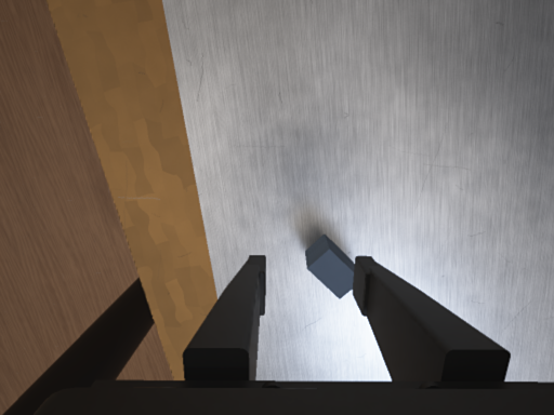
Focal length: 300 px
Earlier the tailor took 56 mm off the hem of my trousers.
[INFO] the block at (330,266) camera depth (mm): 204
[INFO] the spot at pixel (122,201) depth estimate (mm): 230
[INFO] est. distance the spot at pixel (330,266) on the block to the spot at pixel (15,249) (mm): 1284
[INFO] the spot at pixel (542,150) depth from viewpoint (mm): 208
